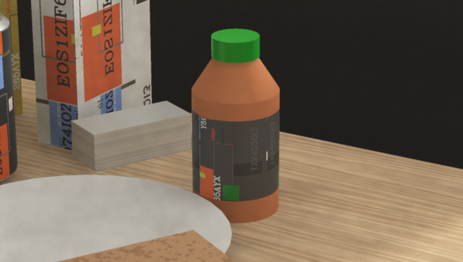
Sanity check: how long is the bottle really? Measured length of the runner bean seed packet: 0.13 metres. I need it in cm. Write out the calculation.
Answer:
Depth ≈ 94.8 cm
Opposite edges: (235, 29), (235, 222)
Apparent span = 222 − 29 = 193 px
Focal length ≈ 1520 px
True span = depth × apparent span ÷ focal length = 94.8 × 193 ÷ 1520 = 12.0 cm
